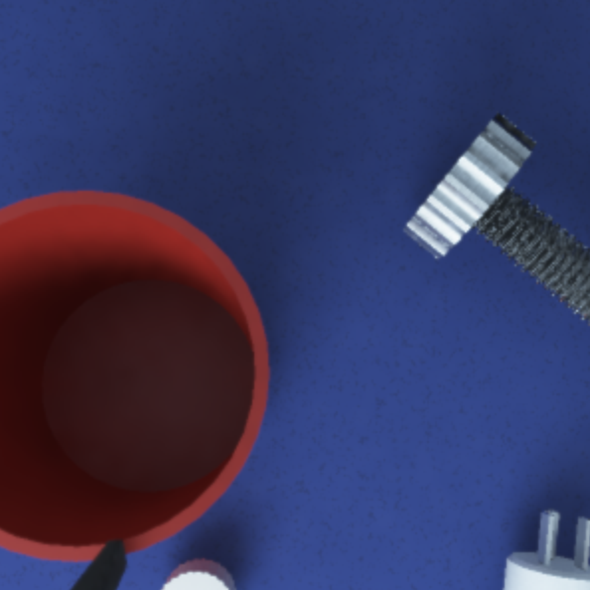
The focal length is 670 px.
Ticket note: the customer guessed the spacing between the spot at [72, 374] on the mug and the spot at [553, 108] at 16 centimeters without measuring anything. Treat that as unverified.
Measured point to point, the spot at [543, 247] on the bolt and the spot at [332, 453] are 9.9 centimeters apart.
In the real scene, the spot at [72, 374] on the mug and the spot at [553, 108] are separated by 20.1 centimeters, point to point.
